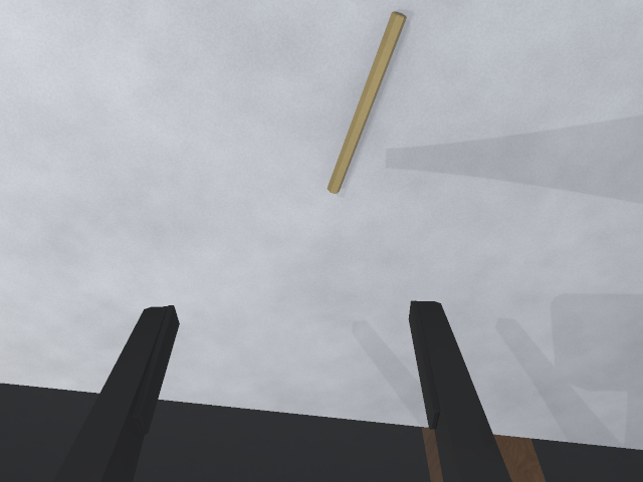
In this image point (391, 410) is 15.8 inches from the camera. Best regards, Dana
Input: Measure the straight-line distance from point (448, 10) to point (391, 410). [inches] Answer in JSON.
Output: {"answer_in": 11.8}
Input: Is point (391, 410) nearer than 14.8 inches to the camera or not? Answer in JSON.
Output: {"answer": false}
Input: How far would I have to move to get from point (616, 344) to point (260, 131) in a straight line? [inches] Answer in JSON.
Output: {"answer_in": 11.4}
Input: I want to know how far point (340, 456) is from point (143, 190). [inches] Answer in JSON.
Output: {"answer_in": 104.2}
